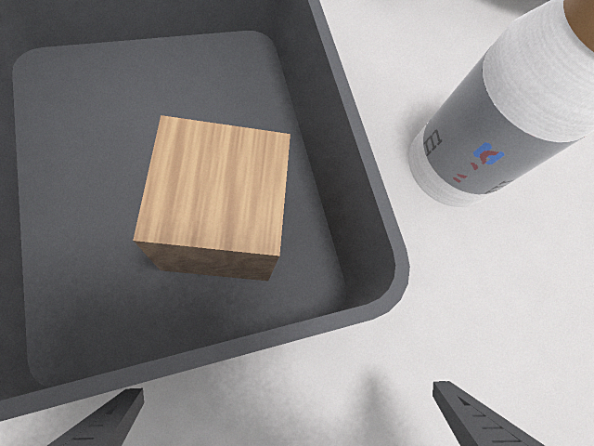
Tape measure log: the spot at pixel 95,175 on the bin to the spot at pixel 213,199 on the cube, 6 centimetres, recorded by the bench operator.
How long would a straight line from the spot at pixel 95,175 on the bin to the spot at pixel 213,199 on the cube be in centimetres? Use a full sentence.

Measured point to point, the spot at pixel 95,175 on the bin and the spot at pixel 213,199 on the cube are 6 centimeters apart.

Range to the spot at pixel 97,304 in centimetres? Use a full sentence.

The z-distance from the camera to the spot at pixel 97,304 is 11.8 centimeters.

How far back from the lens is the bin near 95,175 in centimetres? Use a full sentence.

Along the camera's viewing axis, the bin near 95,175 is 13.1 centimeters out.

